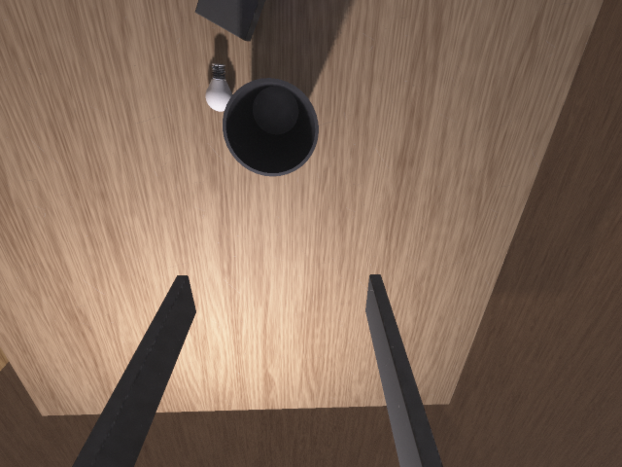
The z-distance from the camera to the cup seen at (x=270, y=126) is 370 mm.
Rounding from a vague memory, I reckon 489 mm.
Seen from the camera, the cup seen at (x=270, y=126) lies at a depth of 370 mm.
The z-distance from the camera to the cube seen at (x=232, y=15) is 283 mm.
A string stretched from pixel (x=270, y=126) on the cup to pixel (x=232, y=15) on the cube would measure 112 mm.
